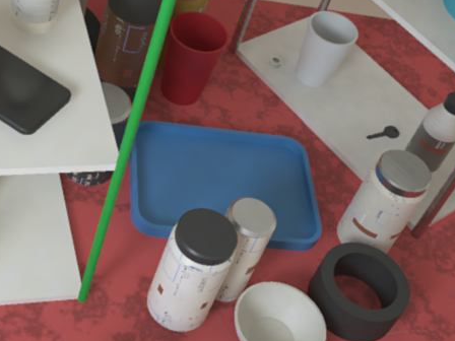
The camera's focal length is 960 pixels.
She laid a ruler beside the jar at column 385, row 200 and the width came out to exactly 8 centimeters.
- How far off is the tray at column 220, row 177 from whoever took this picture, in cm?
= 148
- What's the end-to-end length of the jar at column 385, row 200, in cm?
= 15.1
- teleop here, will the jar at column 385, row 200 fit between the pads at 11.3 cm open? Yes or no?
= Yes
